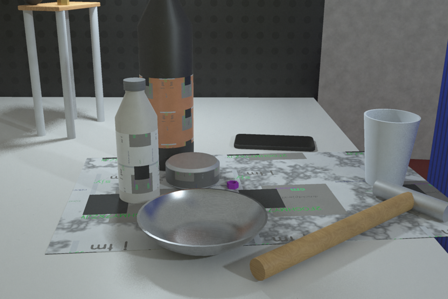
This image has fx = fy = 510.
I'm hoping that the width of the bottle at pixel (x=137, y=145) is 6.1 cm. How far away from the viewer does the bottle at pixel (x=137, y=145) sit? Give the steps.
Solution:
Real size ≈ 5.7 cm
Edge pixels: (116, 141), (158, 139)
Size in pixels = √((158 - 116)² + (141 - 139)²) = 42 px
Depth = focal length · real size / size in pixels = 510 · 5.7 / 42 = 69.2 cm
